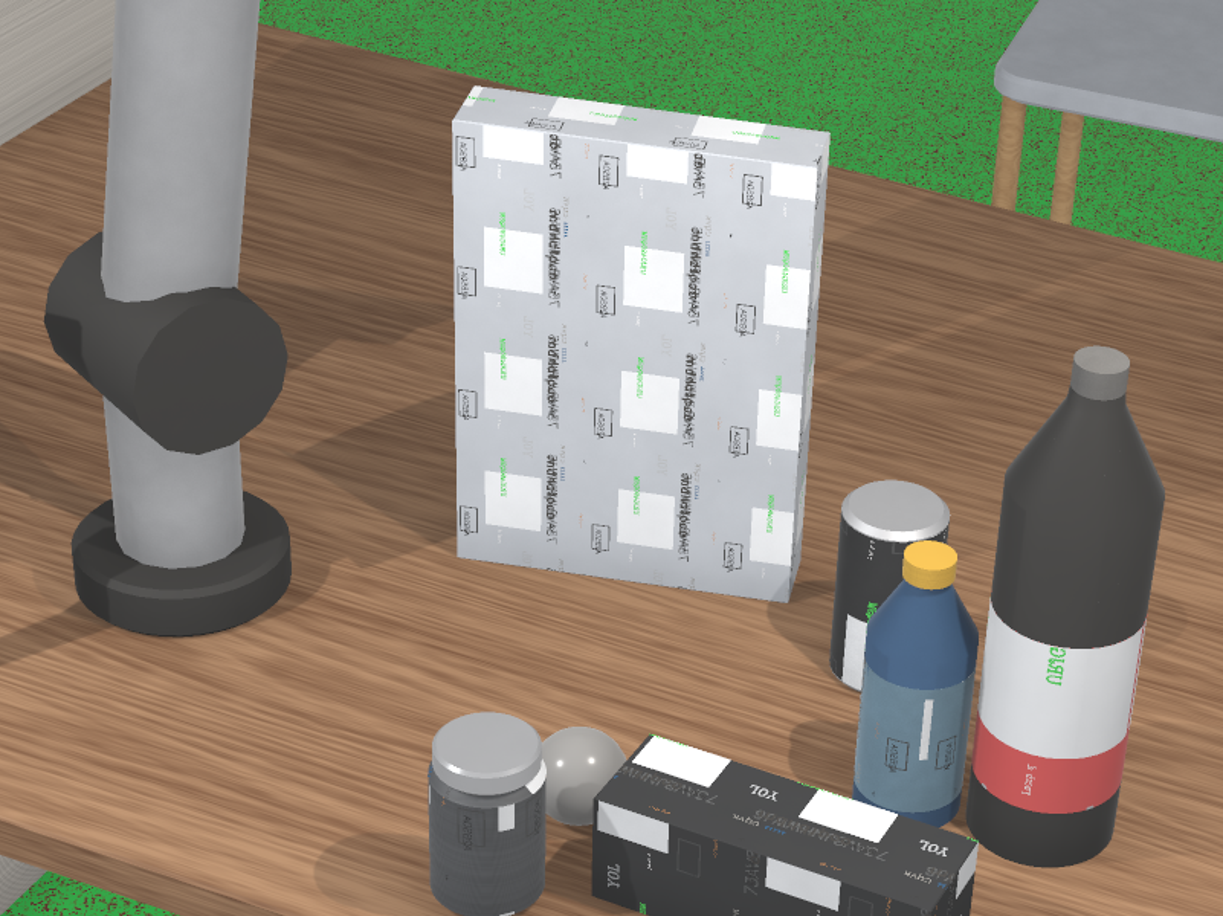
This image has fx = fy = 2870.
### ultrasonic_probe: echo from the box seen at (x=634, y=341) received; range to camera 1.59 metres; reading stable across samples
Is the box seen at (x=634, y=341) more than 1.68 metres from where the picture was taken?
nope

